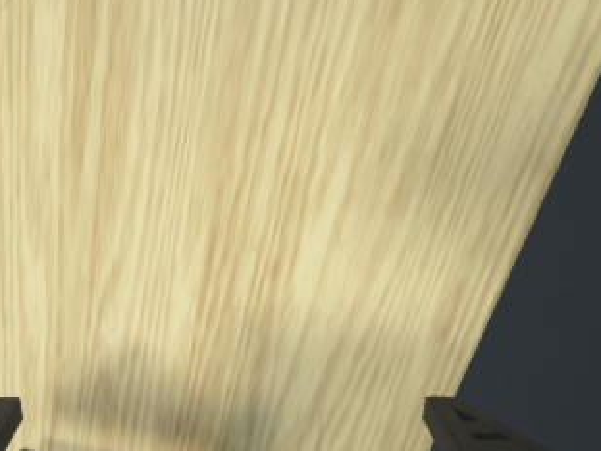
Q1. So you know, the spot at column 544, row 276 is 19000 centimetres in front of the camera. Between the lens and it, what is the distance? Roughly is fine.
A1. I think there's been a mix-up: it looks like 101 centimetres, not 19000 centimetres.

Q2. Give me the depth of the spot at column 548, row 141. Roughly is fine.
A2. 13 centimetres

